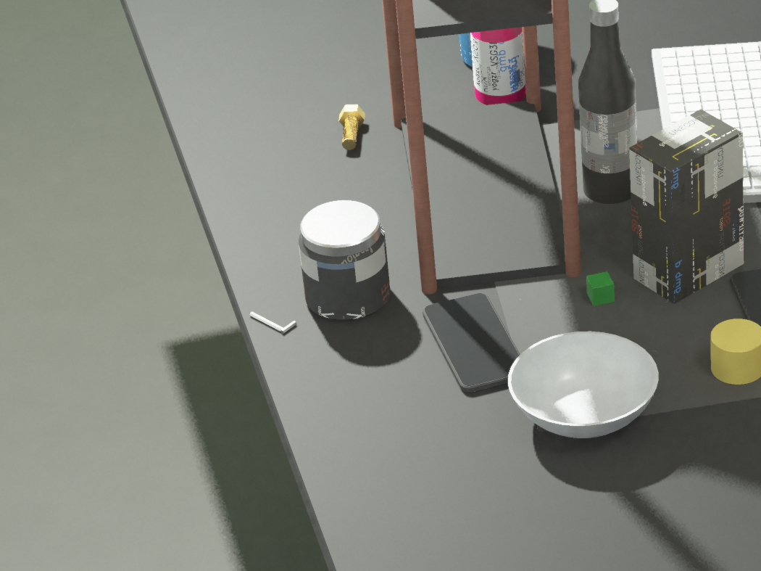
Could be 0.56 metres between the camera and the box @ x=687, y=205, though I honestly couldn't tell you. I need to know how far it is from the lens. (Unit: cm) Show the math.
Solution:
Physical size ≈ 11.7 cm
Endpoints: (631, 208), (742, 204)
Size in pixels = sqrt((742 - 631)^2 + (208 - 204)^2) = 111 px
Focal length ≈ 2890 px
Depth = focal length * physical size / size in pixels = 2890 * 11.7 / 111 = 304.6 cm
